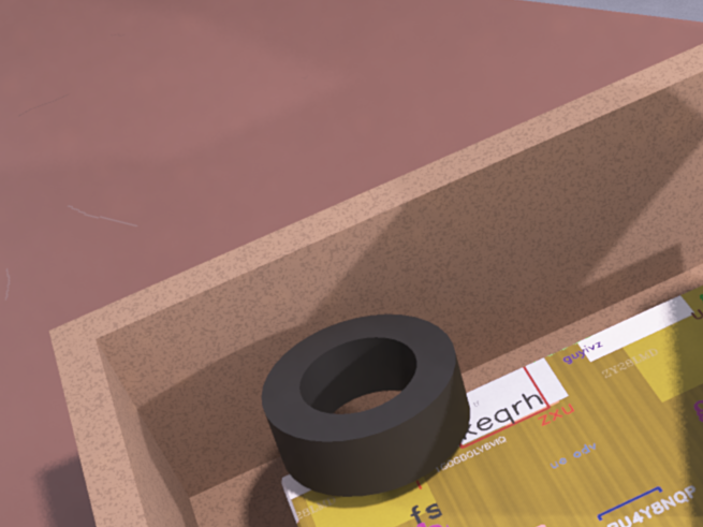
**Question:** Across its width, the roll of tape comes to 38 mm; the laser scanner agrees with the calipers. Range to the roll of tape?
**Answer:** ~275 mm.

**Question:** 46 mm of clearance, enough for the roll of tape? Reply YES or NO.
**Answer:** YES.

